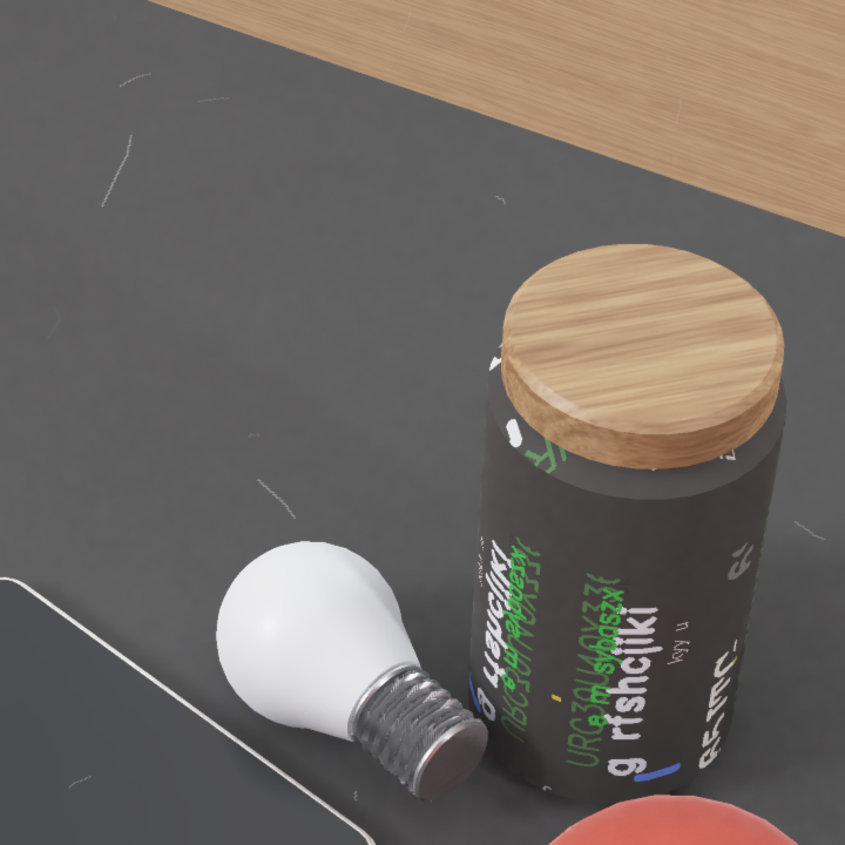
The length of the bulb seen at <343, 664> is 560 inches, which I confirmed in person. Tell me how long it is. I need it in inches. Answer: That 560 inches doesn't fit this picture. I'd estimate 3 inches.
